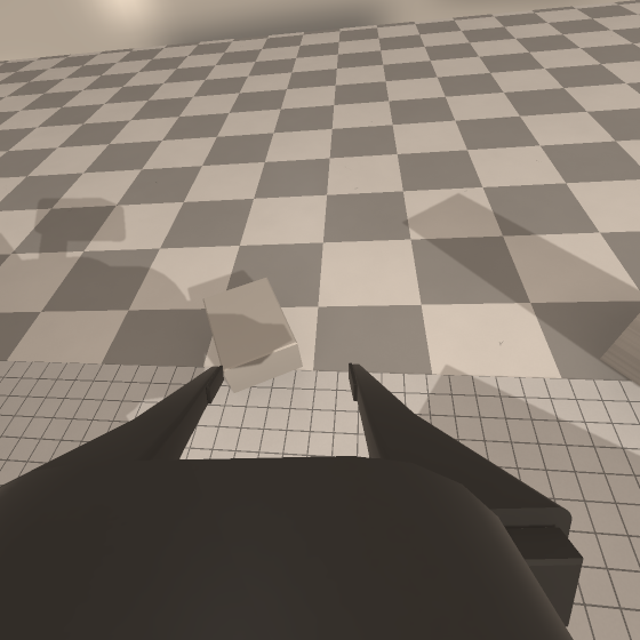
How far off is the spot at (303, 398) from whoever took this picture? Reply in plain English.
The spot at (303, 398) sits about 6.8 inches away.

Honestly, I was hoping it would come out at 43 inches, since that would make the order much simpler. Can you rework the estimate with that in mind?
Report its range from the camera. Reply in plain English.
Its depth is about 6.8 inches.

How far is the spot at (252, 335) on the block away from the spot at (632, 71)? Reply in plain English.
About 18.9 inches, straight-line.

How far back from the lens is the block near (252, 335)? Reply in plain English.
Maybe 6.8 inches.

